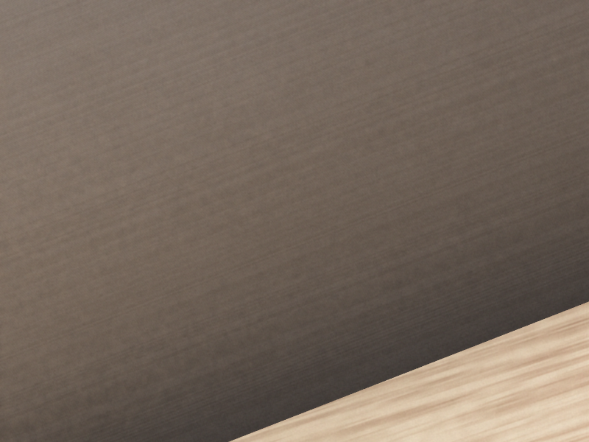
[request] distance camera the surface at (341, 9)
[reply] It's roughly 52.9 cm from the lens.
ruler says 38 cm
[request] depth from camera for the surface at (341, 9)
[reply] 38 cm, as you mentioned.
